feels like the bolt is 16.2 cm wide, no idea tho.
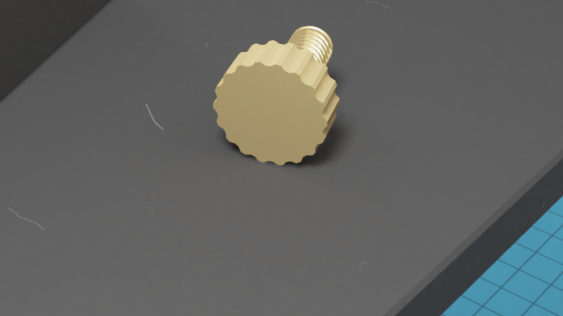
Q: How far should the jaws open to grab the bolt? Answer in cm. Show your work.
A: Depth: about 47.3 cm
Edge pixels: (213, 104), (334, 90)
Size in pixels = sqrt((334 - 213)^2 + (104 - 90)^2) = 122 px
Focal length: about 1180 px
Physical size = depth * size in pixels / focal length = 47.3 * 122 / 1180 = 4.9 cm
